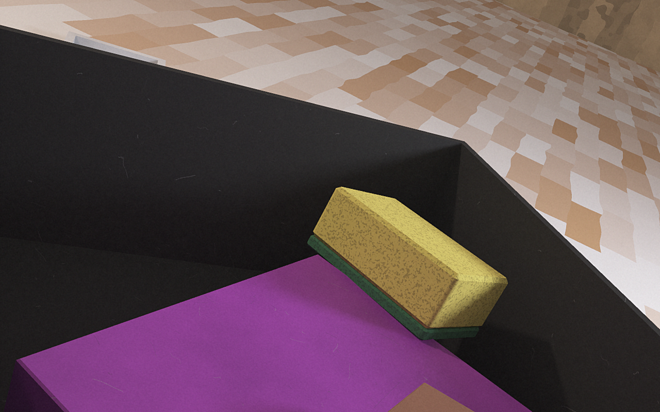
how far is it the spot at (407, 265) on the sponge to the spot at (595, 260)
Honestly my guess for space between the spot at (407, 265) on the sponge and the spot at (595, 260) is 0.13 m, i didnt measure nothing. 0.449 m
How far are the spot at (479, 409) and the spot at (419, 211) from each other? 0.199 m
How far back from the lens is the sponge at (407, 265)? 0.342 m
